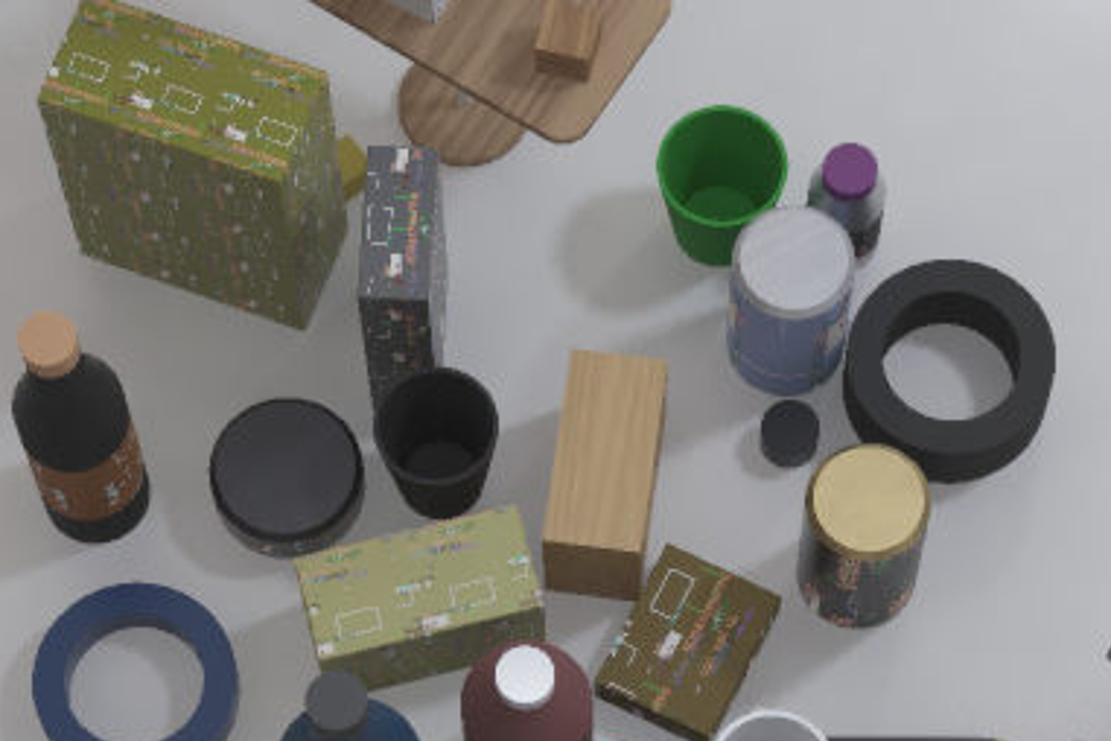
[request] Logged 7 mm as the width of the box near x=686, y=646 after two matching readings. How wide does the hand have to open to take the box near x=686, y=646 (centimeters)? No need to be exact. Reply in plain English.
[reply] About 7 centimeters, going by the photo. Is 7 mm a typo?
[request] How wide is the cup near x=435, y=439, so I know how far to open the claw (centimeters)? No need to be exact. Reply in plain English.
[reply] Somewhere near 6 centimeters.
